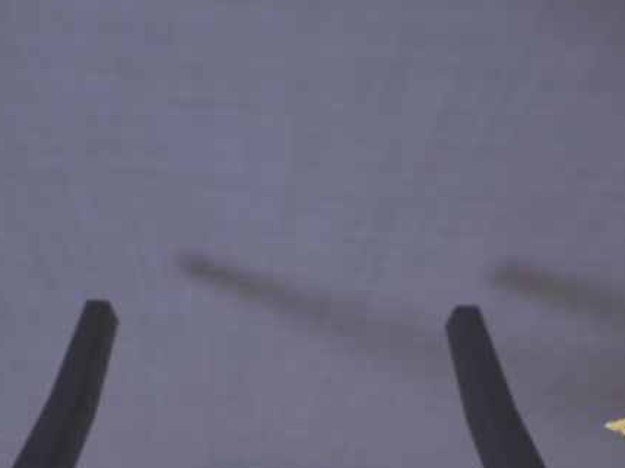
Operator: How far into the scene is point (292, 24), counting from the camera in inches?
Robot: Roughly 3.1 inches from the viewpoint.
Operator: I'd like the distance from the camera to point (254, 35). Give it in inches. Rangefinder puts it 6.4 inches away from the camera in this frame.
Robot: It's 6.4 inches.
